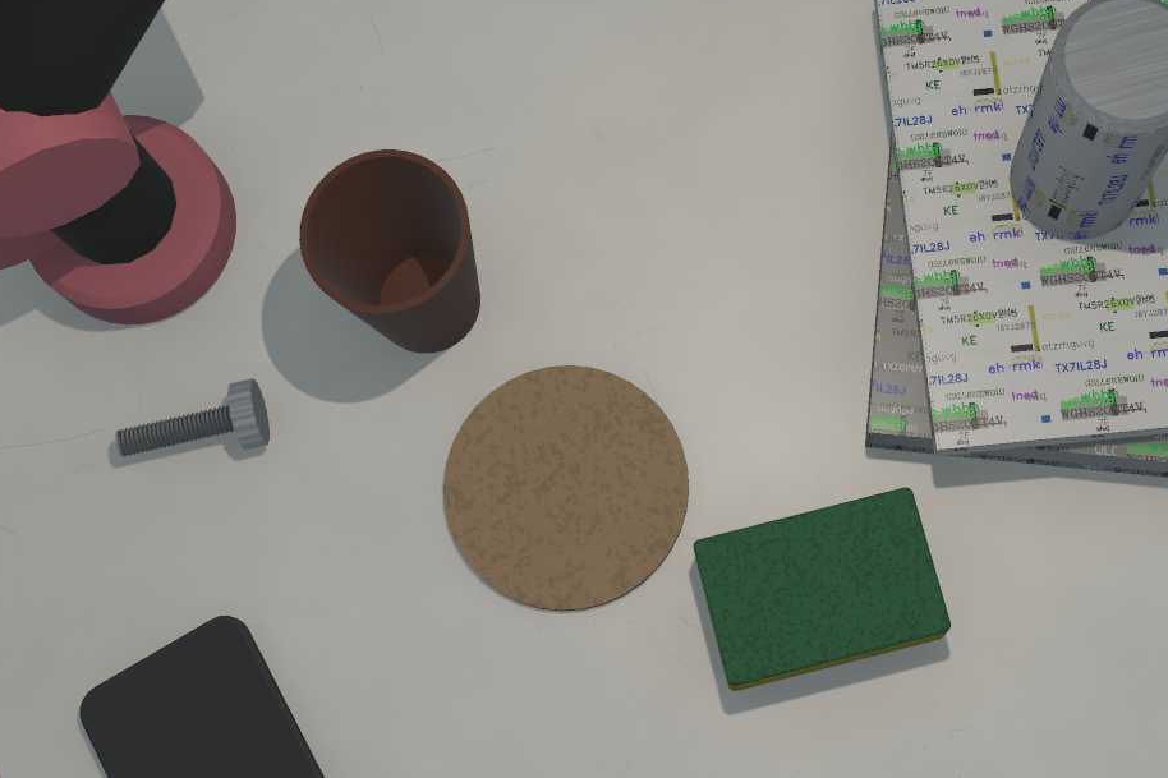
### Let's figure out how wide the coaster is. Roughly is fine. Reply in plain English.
The coaster measures 0.1 m across.

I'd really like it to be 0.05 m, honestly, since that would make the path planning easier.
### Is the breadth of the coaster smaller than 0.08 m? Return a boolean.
False

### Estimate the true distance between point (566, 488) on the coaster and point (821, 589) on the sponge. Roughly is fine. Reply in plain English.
Point (566, 488) on the coaster and point (821, 589) on the sponge are 0.12 m apart.

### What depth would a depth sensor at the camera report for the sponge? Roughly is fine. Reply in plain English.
The range from the camera to the sponge is 0.8 m.

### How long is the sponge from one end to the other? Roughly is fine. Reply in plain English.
Along its longest axis, the sponge measures 0.09 m.

